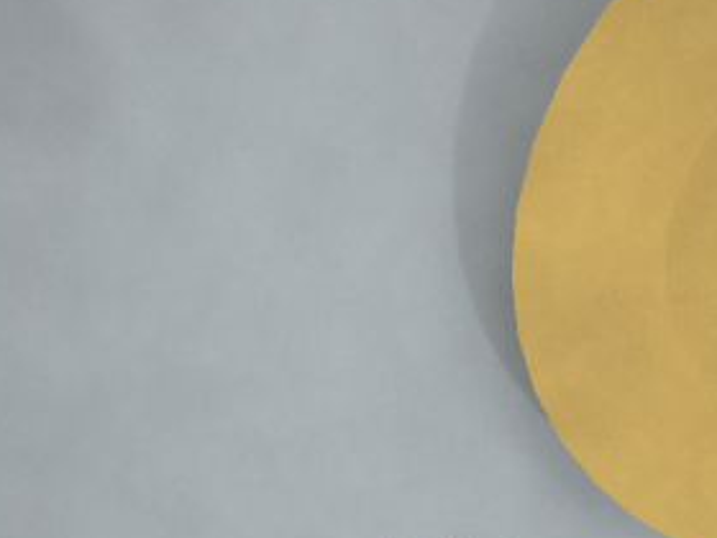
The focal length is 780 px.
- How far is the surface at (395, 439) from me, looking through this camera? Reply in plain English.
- 23.4 cm, roughly.
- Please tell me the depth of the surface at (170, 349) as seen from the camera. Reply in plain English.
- Around 23.3 cm.
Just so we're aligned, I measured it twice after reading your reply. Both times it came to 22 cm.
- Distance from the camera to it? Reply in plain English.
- No need to estimate: it's 22 cm.
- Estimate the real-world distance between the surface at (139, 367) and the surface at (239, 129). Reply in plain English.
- It comes to 7.3 cm.
